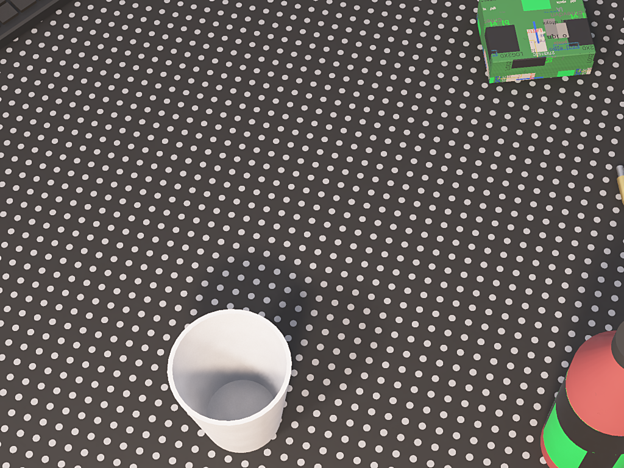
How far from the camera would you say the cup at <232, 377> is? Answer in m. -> 0.834
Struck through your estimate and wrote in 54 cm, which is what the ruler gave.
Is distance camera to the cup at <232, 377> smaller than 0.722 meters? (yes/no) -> yes
